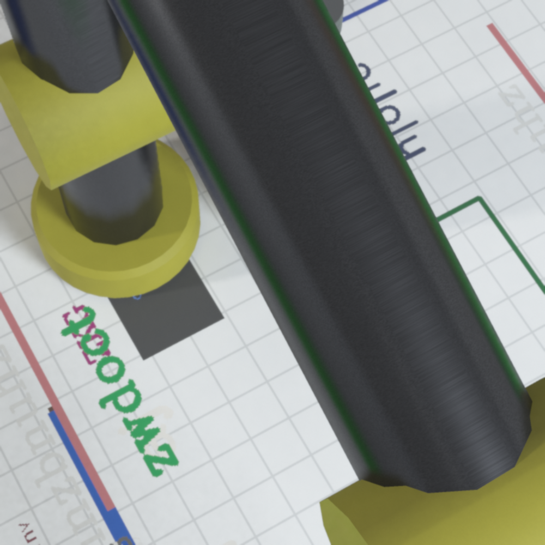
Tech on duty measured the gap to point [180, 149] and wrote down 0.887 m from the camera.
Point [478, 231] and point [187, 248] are 0.184 m apart.
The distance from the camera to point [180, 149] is 0.887 m.
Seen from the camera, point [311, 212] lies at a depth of 0.4 m.
